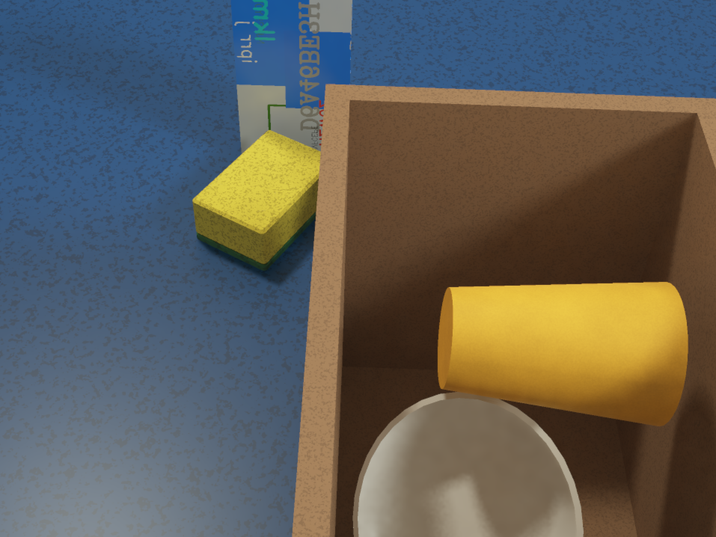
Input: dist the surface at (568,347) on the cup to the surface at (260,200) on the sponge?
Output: 330 mm
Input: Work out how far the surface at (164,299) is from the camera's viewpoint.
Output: 708 mm
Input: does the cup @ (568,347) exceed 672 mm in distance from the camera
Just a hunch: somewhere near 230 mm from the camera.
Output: No
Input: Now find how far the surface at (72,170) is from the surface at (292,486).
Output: 335 mm
